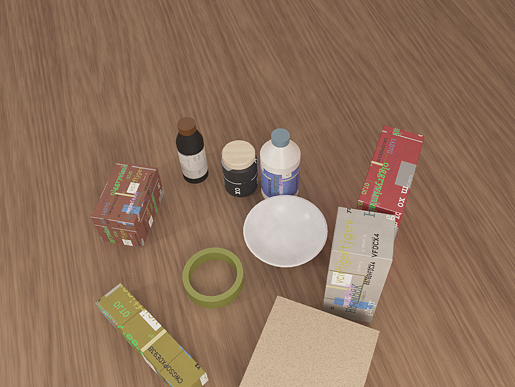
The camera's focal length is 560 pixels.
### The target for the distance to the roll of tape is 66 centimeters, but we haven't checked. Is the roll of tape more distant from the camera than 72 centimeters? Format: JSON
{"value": true}

